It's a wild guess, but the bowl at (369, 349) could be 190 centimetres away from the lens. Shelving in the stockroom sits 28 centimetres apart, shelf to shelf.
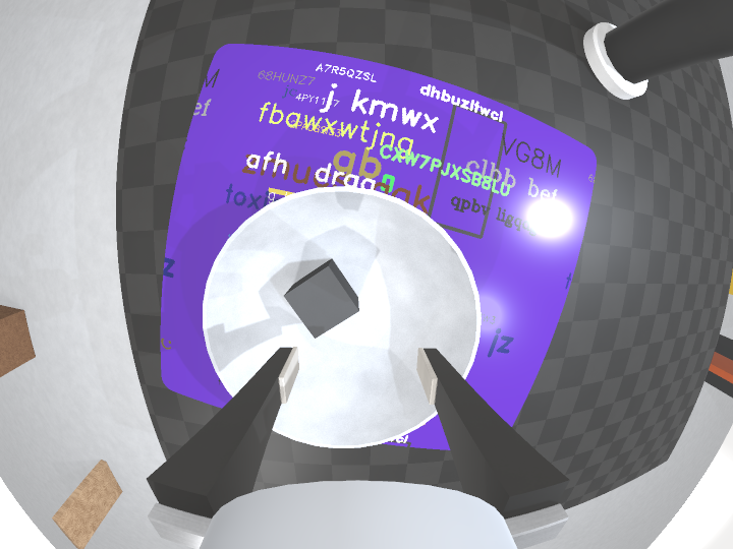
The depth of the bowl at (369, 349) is 25 centimetres.
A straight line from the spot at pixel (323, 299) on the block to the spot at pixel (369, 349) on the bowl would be 7.2 centimetres long.
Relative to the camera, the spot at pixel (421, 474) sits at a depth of 28.7 centimetres.
